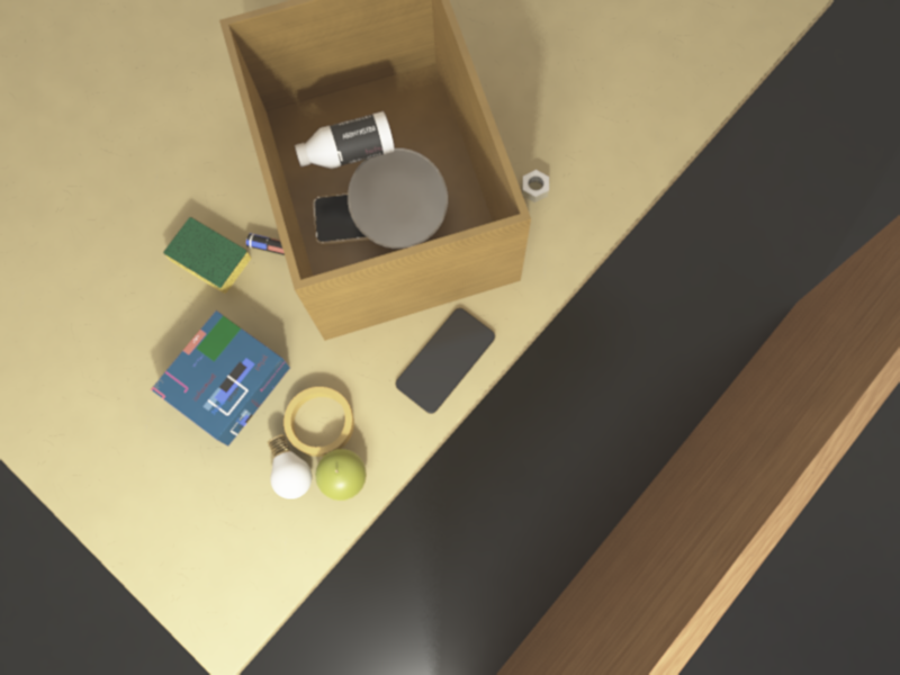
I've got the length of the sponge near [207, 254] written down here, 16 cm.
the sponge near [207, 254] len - 16 cm.
